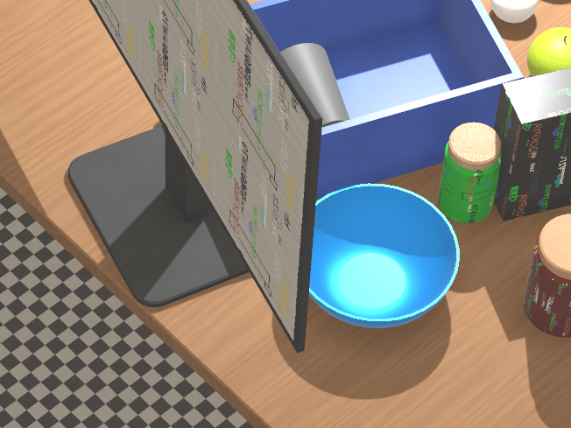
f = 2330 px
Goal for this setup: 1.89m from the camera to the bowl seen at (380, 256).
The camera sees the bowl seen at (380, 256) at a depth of 2.57m.
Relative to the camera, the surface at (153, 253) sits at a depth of 2.55m.
